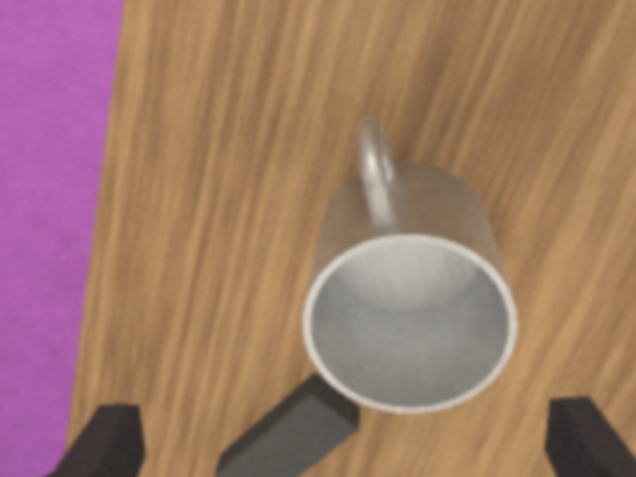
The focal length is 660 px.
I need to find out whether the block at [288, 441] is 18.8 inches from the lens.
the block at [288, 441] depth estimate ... 15.1 inches
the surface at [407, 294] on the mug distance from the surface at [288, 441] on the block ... 4.4 inches
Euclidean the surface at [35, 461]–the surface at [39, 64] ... 41.1 inches
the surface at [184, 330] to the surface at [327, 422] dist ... 3.8 inches
